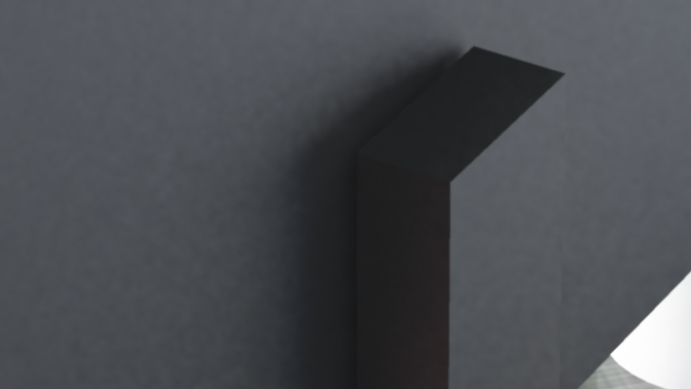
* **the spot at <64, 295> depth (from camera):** 1.137 m.
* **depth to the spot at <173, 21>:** 1.145 m.
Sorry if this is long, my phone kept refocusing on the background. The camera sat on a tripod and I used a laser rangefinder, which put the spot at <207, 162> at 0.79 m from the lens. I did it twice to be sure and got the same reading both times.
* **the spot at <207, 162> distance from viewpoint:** 0.79 m.
